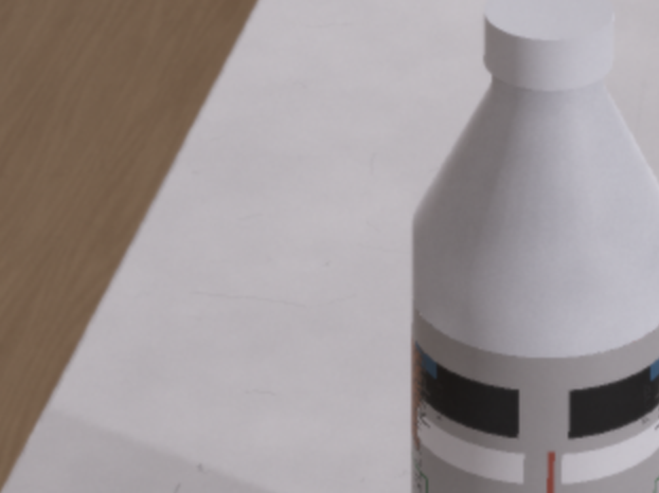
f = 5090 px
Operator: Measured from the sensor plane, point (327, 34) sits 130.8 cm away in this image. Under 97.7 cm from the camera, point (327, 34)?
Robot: no
